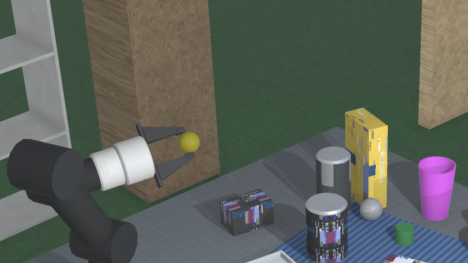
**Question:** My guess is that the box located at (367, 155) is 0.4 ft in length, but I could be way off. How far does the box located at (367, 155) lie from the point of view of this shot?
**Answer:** 6.9 ft.

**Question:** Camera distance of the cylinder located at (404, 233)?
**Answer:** 6.7 ft.

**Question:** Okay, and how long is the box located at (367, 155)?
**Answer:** 0.6 ft.

